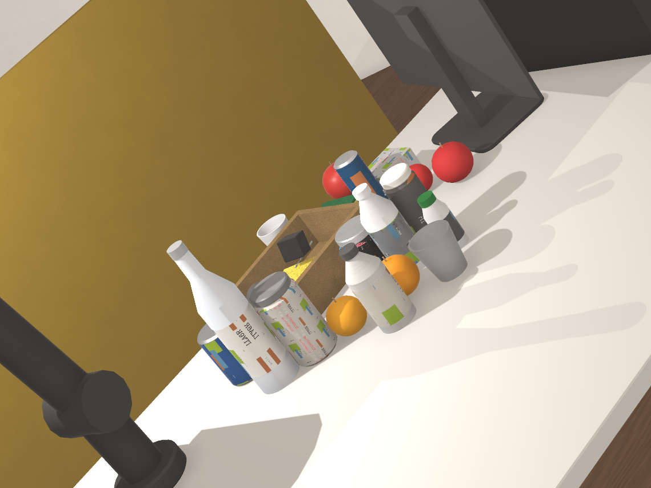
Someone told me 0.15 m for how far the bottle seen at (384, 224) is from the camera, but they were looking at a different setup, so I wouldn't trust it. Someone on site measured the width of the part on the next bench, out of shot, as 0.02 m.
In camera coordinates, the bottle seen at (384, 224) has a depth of 2.14 m.
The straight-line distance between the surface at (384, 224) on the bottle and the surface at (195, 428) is 0.48 m.
